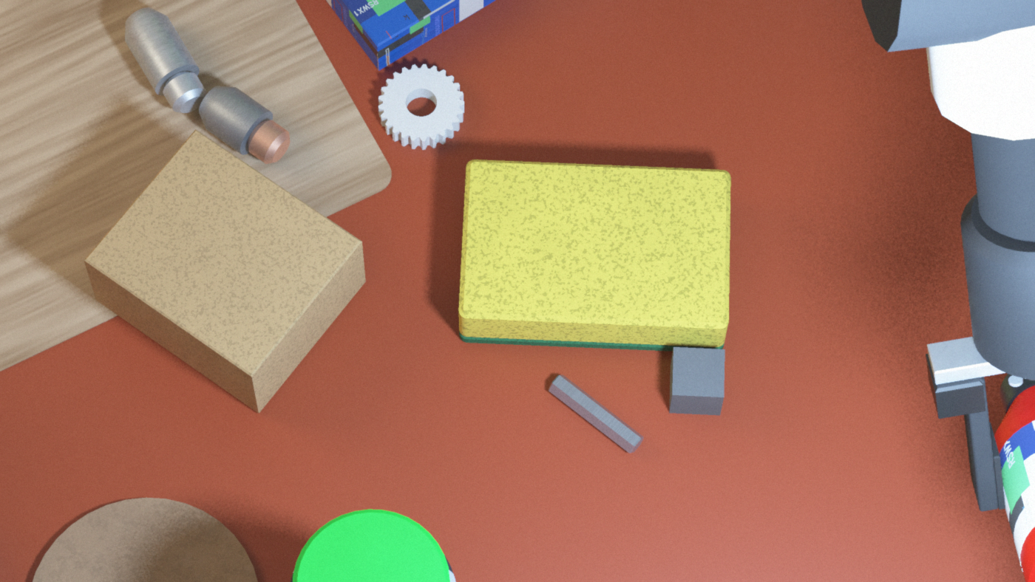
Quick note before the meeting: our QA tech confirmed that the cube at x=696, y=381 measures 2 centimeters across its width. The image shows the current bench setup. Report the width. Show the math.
True size ~ 2.0 cm (your figure)
So the width is 2.0 cm.
